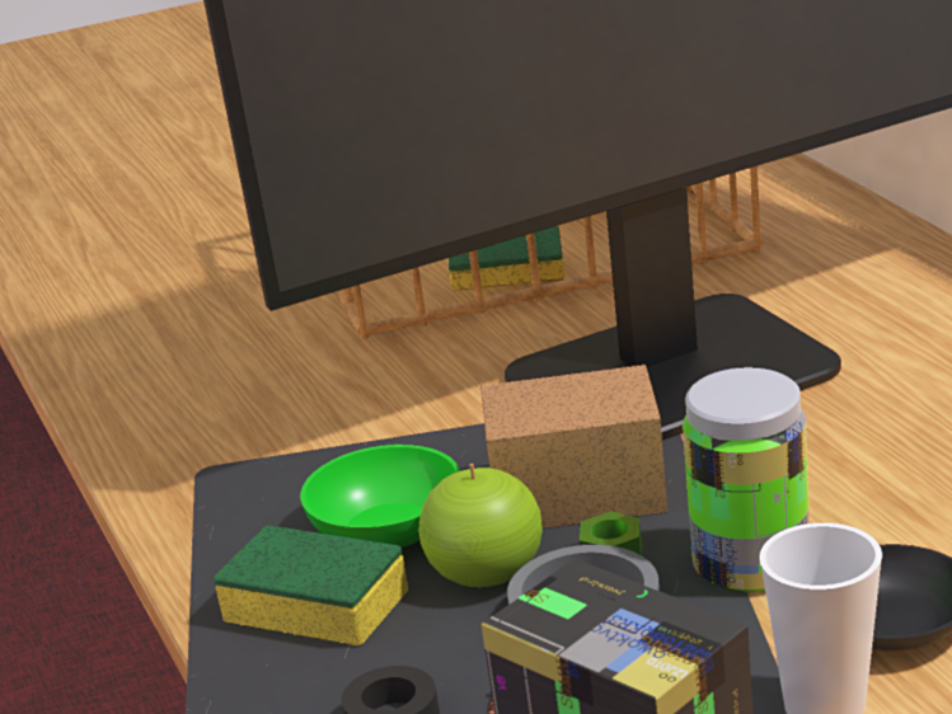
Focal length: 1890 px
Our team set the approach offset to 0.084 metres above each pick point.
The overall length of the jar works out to 0.138 metres.
